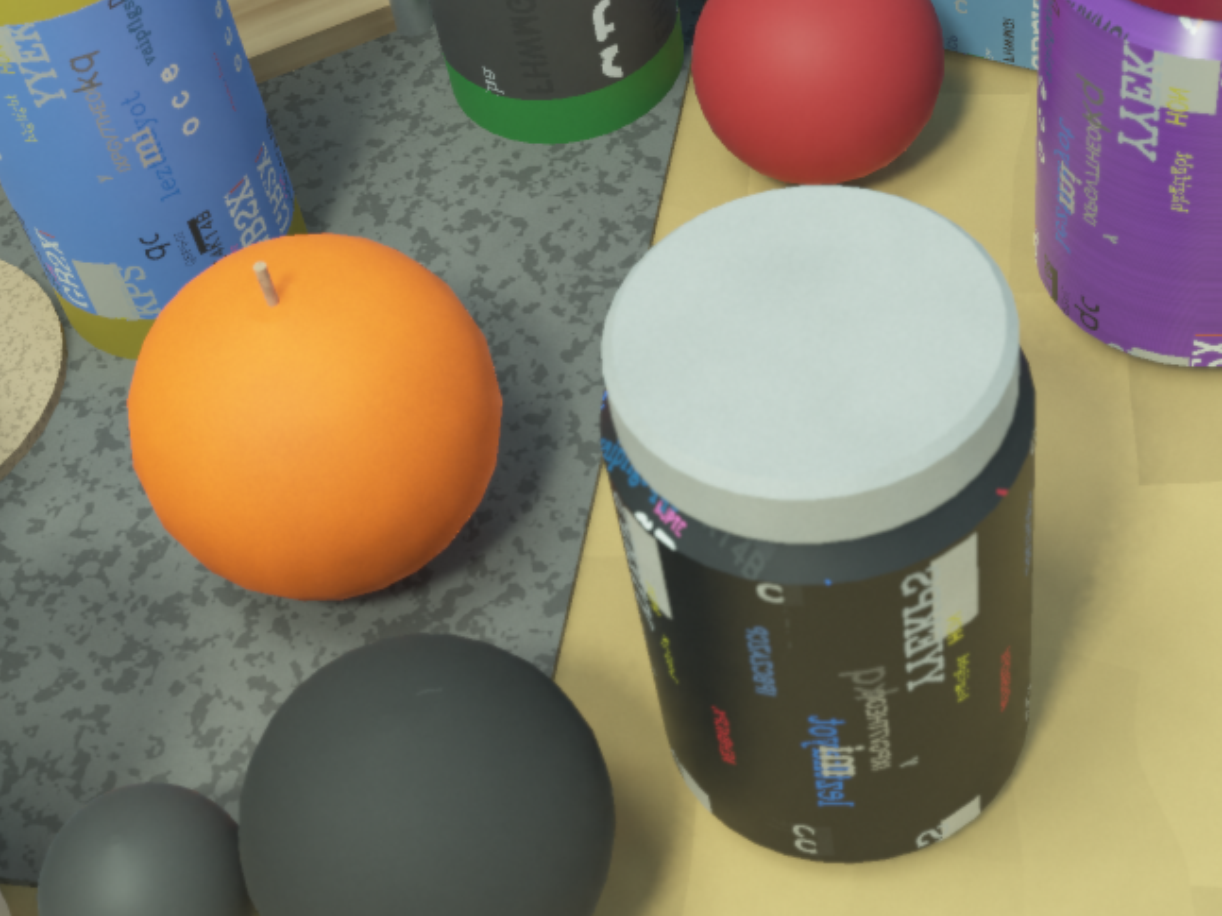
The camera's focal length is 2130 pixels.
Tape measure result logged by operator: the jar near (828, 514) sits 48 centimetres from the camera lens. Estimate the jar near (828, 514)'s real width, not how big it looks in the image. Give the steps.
Depth = 48.0 cm (your figure)
Endpoints: (618, 524), (1032, 524)
Size in the image = 1032 - 618 = 414 px
Real size = depth × size in the image / focal length = 48.0 × 414 / 2130 = 9.3 cm
